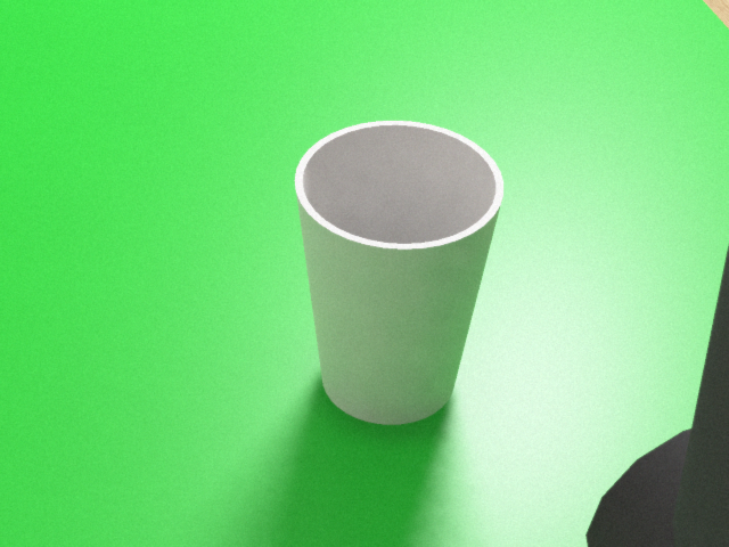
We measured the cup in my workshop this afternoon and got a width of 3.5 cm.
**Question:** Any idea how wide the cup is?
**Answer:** 3.5 cm wide.

